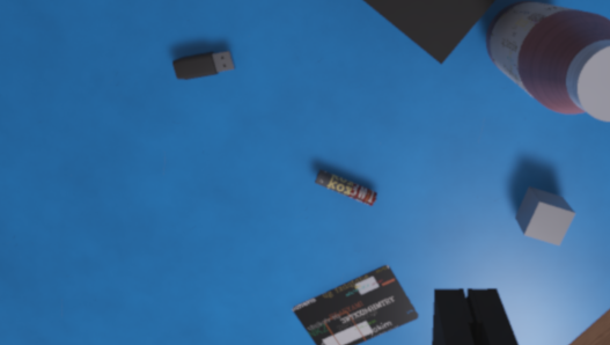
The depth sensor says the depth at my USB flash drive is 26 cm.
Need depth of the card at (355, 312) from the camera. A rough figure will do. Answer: That's 40 cm.
